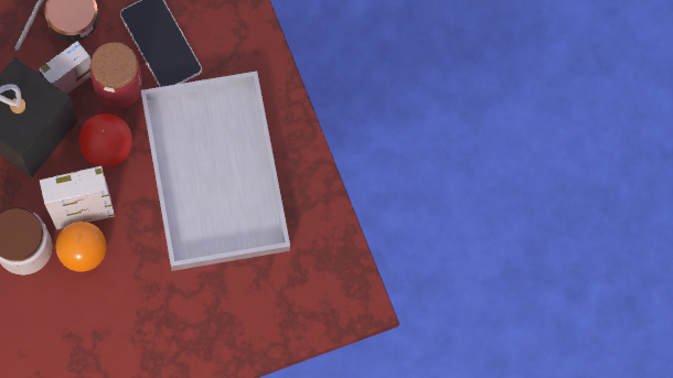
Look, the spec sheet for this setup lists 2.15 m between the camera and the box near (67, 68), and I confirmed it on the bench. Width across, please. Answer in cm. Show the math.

Distance from the camera ~ 215.0 cm (as stated)
Opposite edges: (51, 82), (88, 55)
Apparent span = sqrt((88 - 51)**2 + (82 - 55)**2) = 46 px
Focal length ~ 1380 px
Real span = distance from the camera * apparent span / focal length = 215.0 * 46 / 1380 = 7.2 cm
